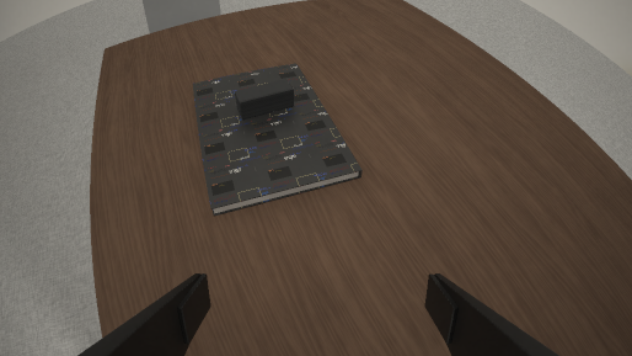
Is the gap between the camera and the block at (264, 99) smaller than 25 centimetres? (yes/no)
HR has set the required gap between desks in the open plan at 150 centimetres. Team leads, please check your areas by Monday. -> No.
